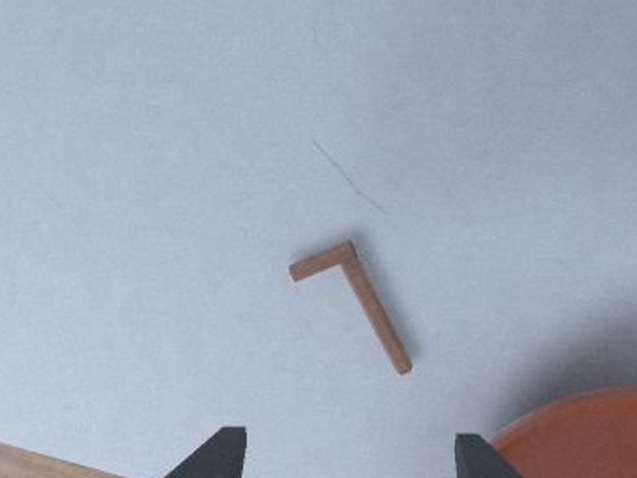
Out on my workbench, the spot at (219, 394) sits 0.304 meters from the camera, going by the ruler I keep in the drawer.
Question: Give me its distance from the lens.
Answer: 0.304 meters

